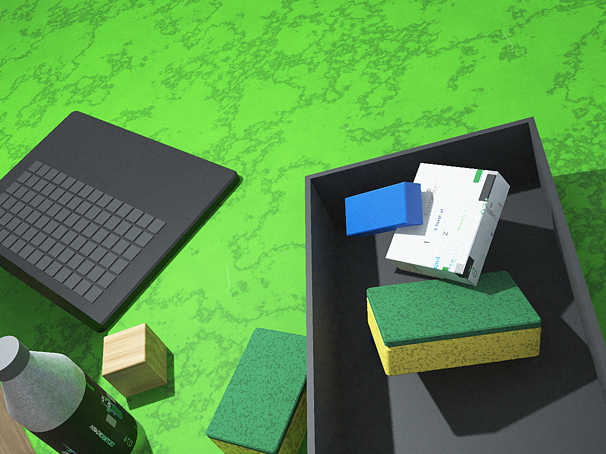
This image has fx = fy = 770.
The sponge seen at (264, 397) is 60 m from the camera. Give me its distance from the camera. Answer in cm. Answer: That 60 m doesn't fit this picture. I'd estimate 60 cm.
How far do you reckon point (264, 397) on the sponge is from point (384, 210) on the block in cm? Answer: 17.5 cm
